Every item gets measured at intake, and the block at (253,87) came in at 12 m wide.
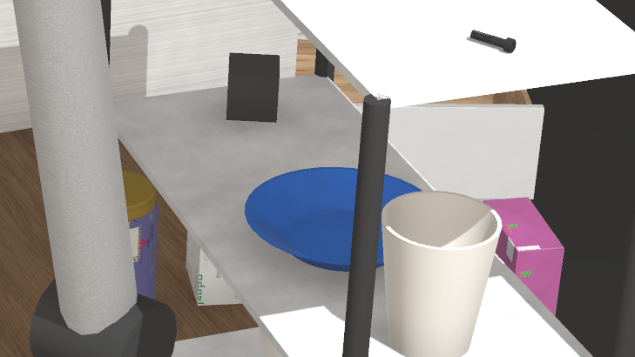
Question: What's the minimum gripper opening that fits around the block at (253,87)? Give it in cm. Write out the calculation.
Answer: 12 m can't be right, so I'll go by the picture.
Distance ≈ 196.1 cm
Edge pixels: (227, 86), (278, 88)
Size in pixels = √((278 − 227)² + (88 − 86)²) = 51 px
Focal length ≈ 2420 px
Physical size = distance × size in pixels ÷ focal length = 196.1 × 51 ÷ 2420 = 4.1 cm
